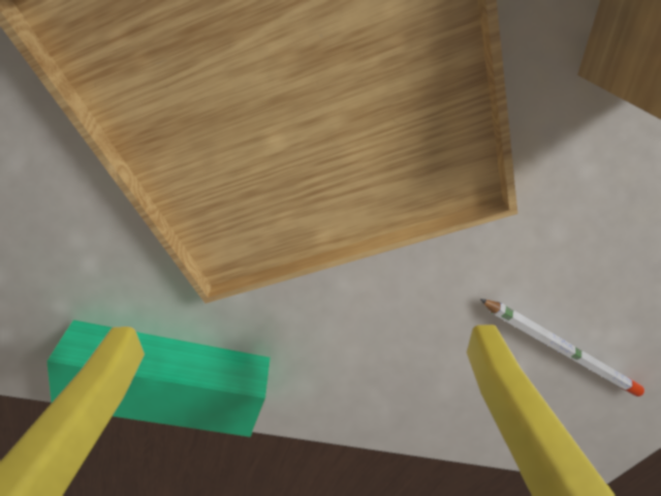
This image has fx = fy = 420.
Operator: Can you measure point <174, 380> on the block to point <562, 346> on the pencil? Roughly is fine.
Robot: 8 inches.
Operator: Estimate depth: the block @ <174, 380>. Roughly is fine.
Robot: 8 inches.
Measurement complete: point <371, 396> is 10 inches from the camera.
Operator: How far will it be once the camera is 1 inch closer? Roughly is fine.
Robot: 9 inches.
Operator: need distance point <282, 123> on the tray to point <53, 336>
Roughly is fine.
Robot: 7 inches.
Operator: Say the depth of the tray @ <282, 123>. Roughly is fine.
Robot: 6 inches.
